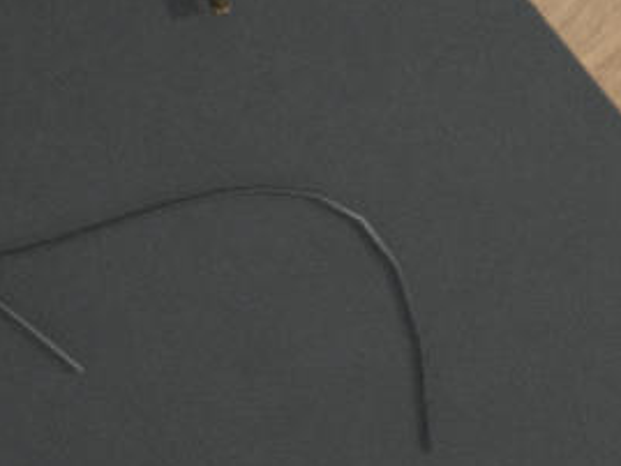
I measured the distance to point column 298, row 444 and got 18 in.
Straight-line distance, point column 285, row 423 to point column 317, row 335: 2 in.
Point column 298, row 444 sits 18 in from the camera.
